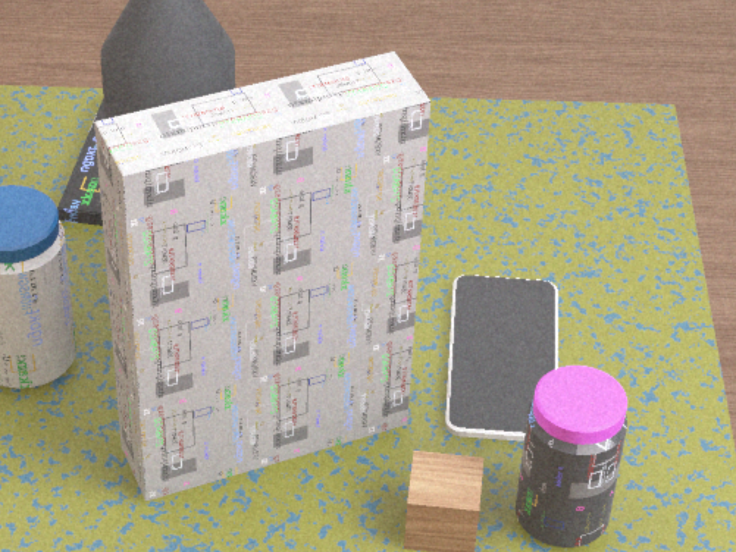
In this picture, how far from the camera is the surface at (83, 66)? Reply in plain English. That's 282.7 cm.
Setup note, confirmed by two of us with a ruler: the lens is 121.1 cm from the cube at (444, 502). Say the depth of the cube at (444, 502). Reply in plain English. It's 121.1 cm.
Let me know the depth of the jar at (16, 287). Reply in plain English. 126.2 cm from the camera.
